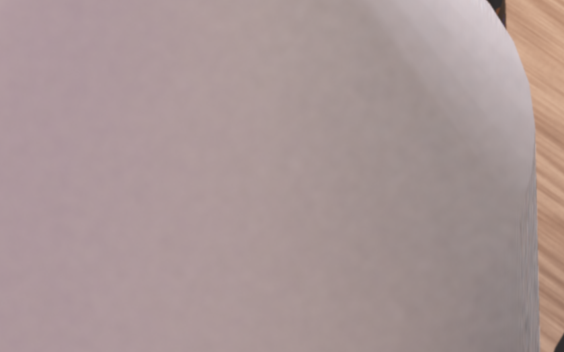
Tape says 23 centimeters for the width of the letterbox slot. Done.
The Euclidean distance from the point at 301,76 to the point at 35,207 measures 4 centimeters.
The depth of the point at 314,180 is 40.5 centimeters.
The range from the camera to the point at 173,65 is 39.5 centimeters.
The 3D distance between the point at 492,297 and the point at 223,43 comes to 6.1 centimeters.
